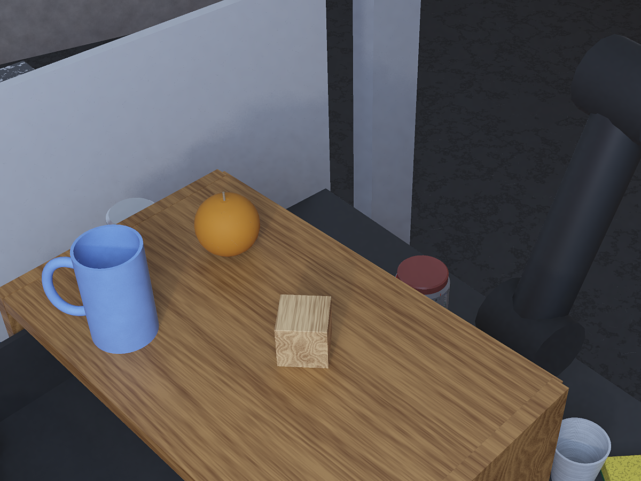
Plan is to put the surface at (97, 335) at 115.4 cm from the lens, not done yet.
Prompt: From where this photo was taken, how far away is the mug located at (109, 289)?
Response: The camera sees the mug located at (109, 289) at a depth of 83.3 cm.

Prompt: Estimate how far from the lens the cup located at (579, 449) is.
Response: The cup located at (579, 449) has a depth from the camera of 128 cm.

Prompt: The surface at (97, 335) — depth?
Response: Relative to the camera, the surface at (97, 335) sits at a depth of 87.9 cm.

